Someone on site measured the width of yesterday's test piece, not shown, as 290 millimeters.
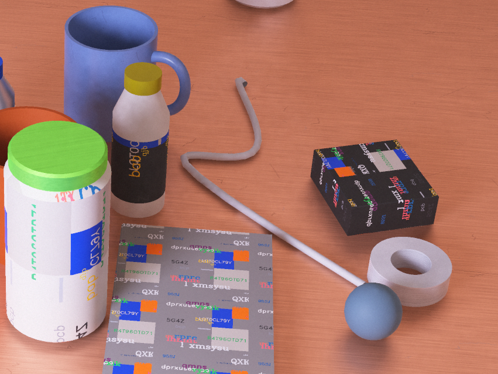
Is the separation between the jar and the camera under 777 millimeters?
no

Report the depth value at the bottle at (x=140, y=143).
1116 millimeters.

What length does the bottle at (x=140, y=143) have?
around 134 millimeters

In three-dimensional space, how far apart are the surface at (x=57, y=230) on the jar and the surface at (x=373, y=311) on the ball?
It's about 243 millimeters.

